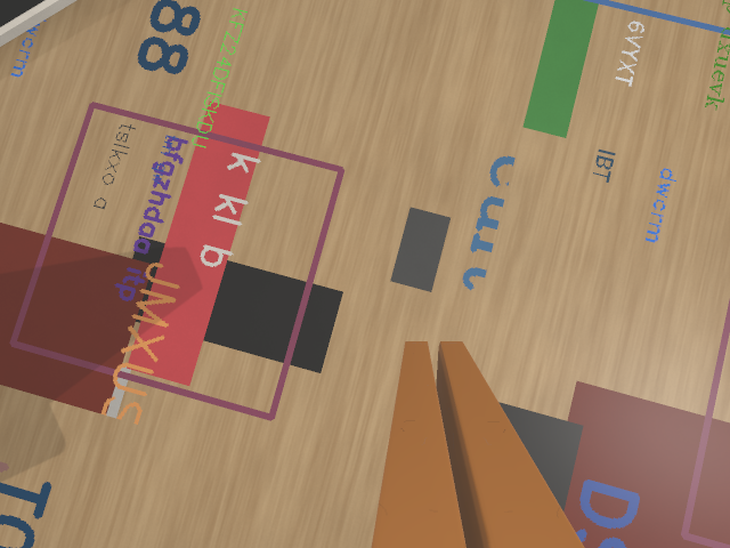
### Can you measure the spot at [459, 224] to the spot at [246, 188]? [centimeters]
10 cm

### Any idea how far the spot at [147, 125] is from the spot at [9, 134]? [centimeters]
6 cm

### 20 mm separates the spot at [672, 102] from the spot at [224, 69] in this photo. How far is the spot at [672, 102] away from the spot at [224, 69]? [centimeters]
Roughly 20 cm. The 20 mm figure must have the wrong number or unit.

